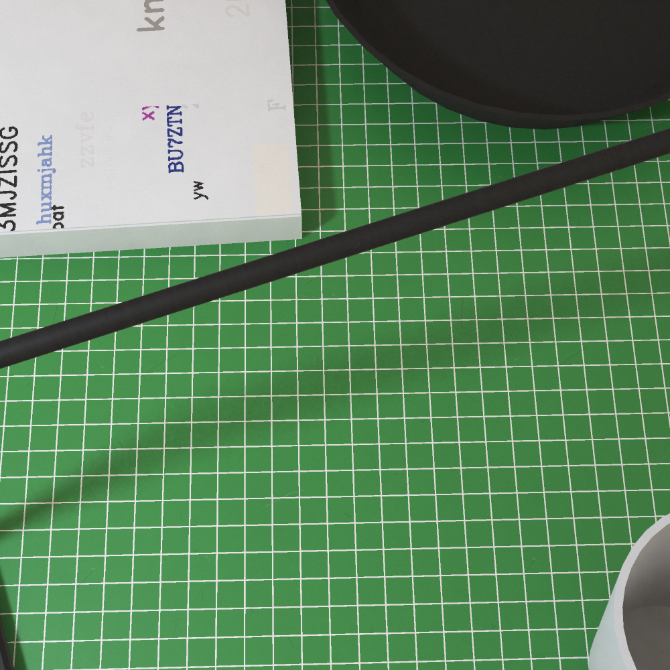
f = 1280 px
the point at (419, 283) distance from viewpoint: 23.7 in
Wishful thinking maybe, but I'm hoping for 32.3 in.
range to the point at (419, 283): 23.7 in
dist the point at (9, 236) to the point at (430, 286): 7.7 in
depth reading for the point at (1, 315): 23.4 in
